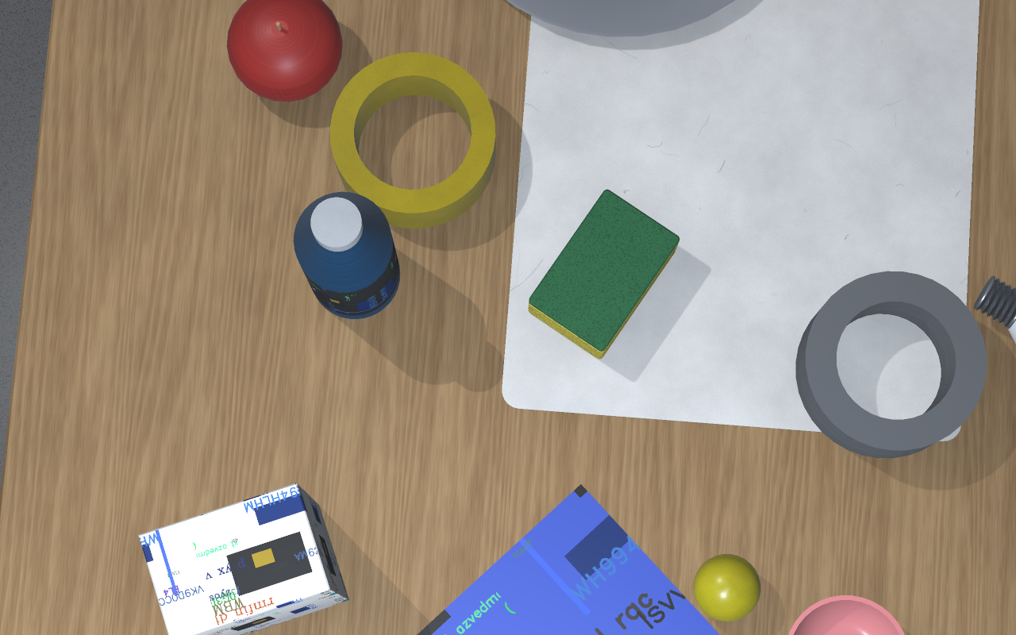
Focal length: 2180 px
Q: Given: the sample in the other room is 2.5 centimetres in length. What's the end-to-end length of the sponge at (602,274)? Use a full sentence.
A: The overall length of the sponge at (602,274) works out to 9 centimetres.
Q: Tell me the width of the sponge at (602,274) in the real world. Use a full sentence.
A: The span of the sponge at (602,274) from edge to edge is 6 centimetres.
